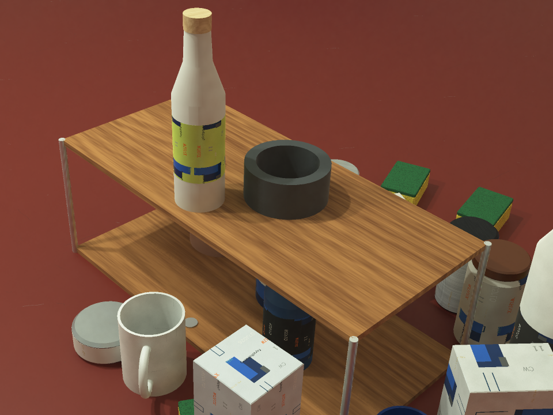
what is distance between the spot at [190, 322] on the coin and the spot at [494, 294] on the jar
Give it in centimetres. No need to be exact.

38

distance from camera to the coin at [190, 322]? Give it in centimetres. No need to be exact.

105

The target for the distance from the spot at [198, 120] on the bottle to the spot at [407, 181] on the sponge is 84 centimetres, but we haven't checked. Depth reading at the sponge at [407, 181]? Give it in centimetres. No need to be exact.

131

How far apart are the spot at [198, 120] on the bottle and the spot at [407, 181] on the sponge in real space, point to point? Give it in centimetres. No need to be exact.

53

